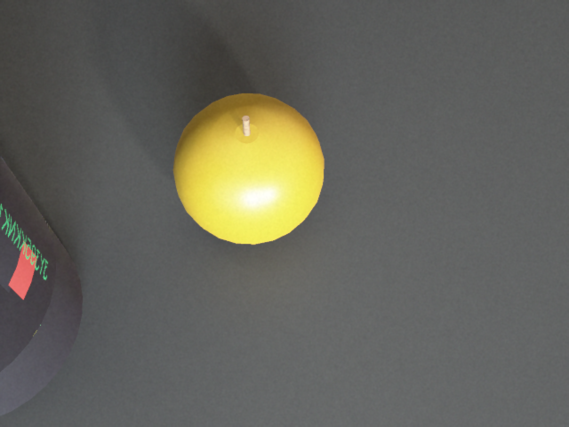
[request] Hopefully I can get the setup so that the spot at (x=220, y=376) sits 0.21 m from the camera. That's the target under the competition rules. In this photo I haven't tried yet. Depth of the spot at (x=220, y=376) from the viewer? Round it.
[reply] ~0.28 m
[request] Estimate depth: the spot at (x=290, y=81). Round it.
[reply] ~0.34 m
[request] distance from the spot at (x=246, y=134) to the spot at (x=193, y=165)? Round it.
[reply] ~0.02 m
